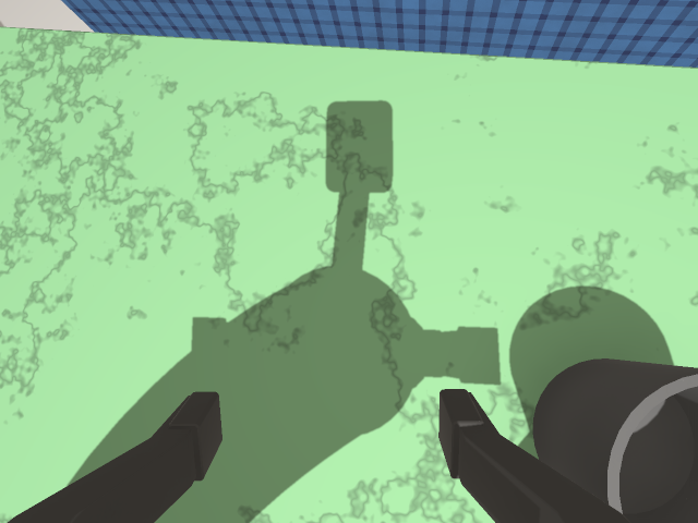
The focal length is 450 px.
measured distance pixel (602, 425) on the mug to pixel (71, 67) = 32.4 cm.
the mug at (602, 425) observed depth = 13.2 cm.
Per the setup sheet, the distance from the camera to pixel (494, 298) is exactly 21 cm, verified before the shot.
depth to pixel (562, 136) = 21.8 cm.
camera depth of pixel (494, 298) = 21 cm.
